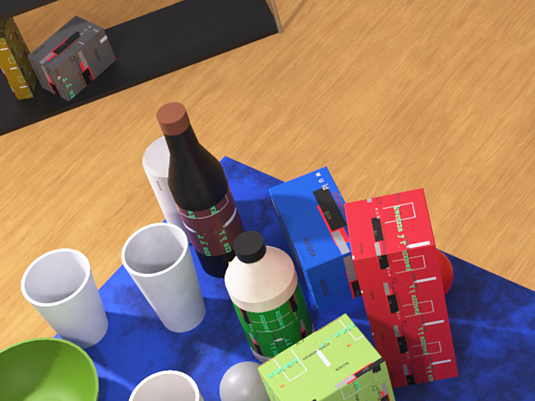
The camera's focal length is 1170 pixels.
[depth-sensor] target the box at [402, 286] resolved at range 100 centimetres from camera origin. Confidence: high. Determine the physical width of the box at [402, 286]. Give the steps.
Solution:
Depth ≈ 100.0 cm (your figure)
Edge pixels: (363, 297), (441, 281)
Size in the image = √((441 - 363)² + (297 - 281)²) = 80 px
Actual size = depth × size in the image / focal length = 100.0 × 80 / 1170 = 6.8 cm
